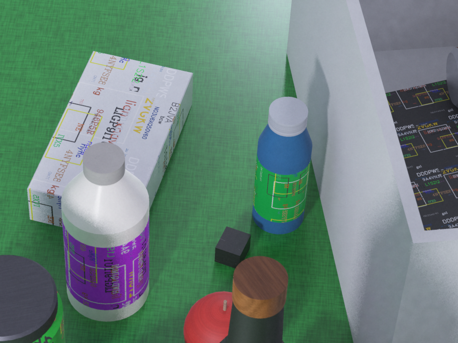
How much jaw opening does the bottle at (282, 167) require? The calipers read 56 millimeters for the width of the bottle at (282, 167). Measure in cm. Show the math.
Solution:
Actual span ≈ 5.6 cm, as given
So the width is 5.6 cm.
